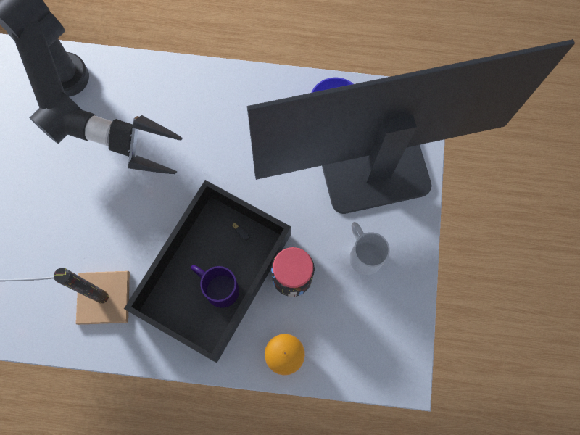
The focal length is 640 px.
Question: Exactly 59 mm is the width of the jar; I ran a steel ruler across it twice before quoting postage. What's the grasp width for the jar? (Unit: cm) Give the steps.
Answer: Real span = 5.9 cm (your figure)
No estimate is needed, so the answer is 5.9 cm.
